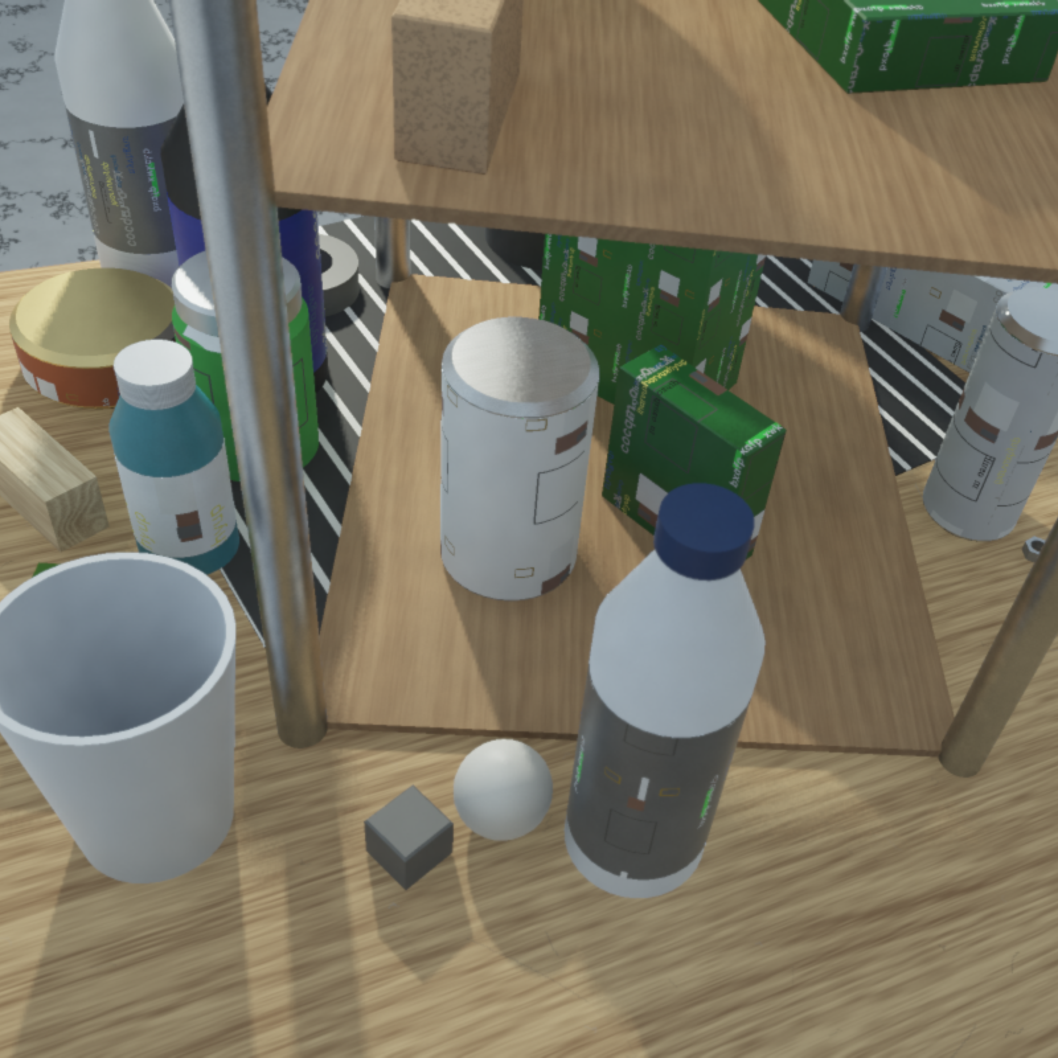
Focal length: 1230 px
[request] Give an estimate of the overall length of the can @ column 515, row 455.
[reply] 13.1 cm
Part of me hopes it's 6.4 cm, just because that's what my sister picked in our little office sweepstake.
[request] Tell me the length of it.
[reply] 13.1 cm
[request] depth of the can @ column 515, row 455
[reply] 51.2 cm
